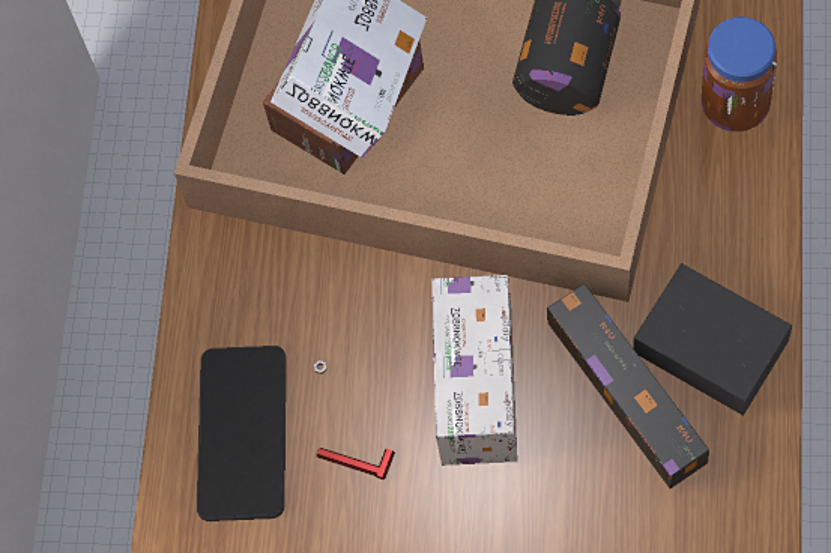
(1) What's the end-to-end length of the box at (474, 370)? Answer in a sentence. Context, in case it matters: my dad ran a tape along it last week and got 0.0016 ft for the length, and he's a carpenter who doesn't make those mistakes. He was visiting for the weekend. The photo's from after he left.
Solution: About 0.5 ft, going by the photo. Is 0.0016 ft a typo?
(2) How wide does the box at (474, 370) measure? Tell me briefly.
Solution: Something like 0.2 ft.
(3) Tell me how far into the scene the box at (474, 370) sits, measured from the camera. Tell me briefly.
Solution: Maybe 6.5 ft.
